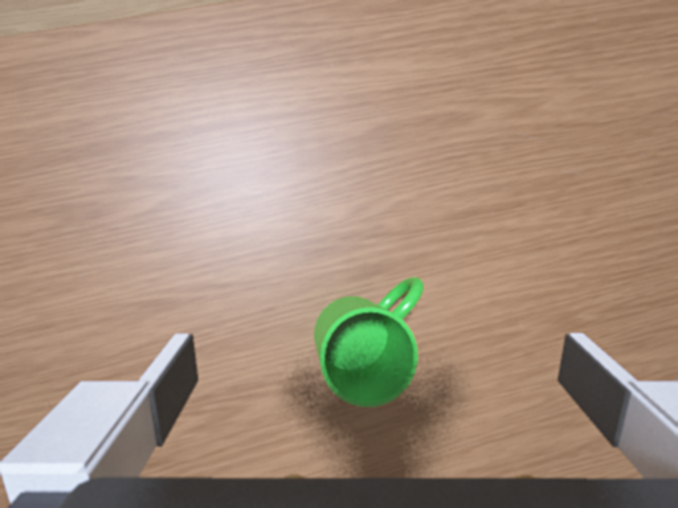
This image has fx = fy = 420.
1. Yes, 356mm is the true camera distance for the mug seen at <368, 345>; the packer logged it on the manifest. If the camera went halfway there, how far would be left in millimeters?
That comes to 178mm.
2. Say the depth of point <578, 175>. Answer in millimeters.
382mm.
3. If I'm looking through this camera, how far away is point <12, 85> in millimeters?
That's 331mm.
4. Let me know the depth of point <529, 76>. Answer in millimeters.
It's 378mm away.
